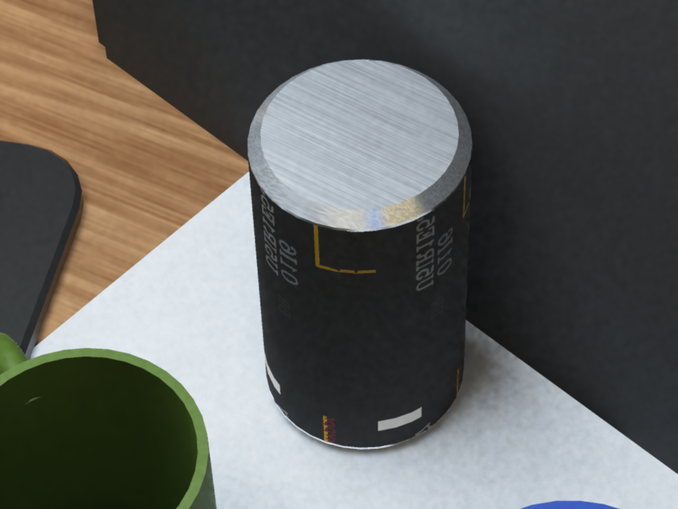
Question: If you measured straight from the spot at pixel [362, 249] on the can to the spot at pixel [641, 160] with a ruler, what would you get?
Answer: approximately 0.083m

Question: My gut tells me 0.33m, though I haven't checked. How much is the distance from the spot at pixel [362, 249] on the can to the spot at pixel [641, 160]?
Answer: approximately 0.083m

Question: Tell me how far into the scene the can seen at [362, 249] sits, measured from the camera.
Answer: approximately 0.63m

